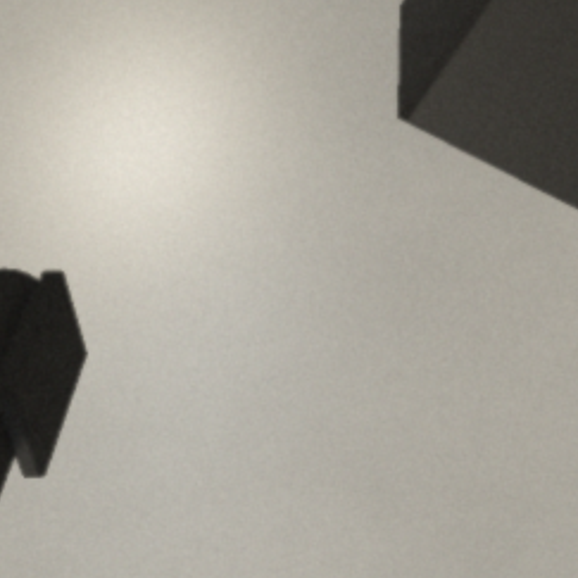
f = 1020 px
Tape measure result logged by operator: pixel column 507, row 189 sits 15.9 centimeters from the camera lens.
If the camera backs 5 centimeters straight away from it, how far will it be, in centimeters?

20.9 centimeters.

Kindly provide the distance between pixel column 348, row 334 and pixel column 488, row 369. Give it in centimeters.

Approx. 2.7 centimeters.

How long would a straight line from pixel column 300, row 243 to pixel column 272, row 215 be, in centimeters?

Approx. 0.7 centimeters.

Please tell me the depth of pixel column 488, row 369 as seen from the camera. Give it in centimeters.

Approx. 18.5 centimeters.

